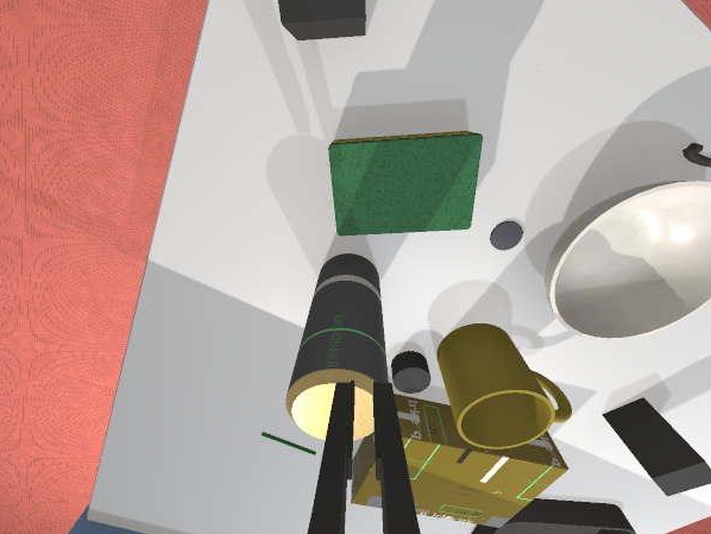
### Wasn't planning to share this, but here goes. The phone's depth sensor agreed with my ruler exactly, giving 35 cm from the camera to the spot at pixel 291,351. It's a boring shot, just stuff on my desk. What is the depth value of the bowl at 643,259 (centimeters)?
The camera depth at the bowl at 643,259 is 27.6 centimetres.

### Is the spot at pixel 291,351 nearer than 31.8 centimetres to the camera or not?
No.

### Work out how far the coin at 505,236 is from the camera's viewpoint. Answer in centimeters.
In camera coordinates, the coin at 505,236 has a depth of 27.2 centimetres.

